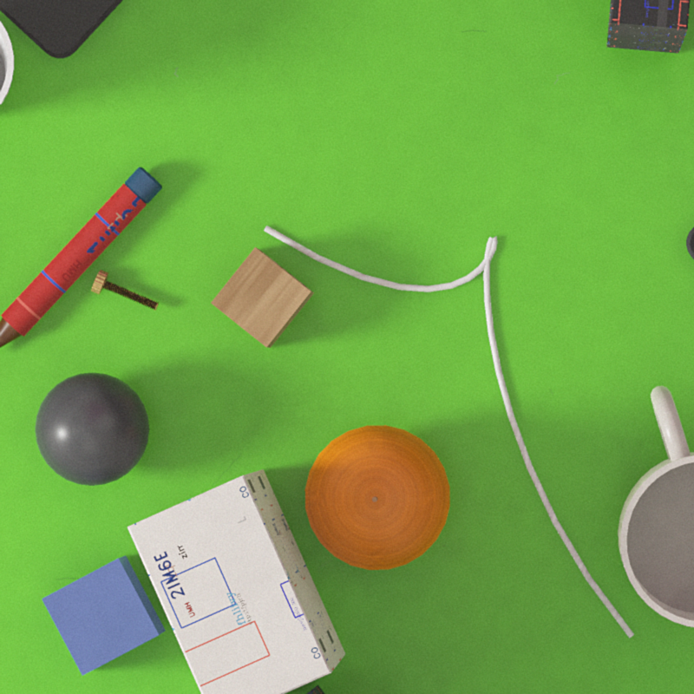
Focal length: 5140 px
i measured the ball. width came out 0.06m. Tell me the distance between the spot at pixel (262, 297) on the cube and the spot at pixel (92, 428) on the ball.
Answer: about 0.12m
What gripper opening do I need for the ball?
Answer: 0.06m
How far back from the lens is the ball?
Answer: about 2.73m
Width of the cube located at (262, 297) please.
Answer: about 0.04m
